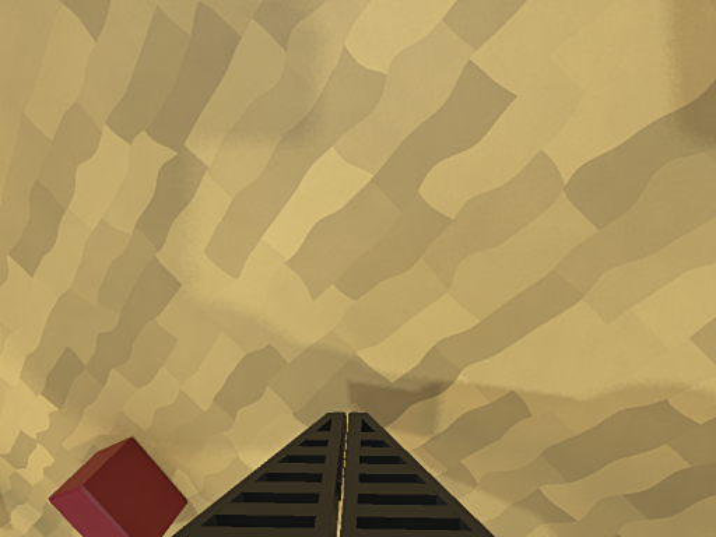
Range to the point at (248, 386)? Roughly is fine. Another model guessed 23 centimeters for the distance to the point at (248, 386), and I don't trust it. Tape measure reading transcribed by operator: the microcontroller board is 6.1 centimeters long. 17 centimeters
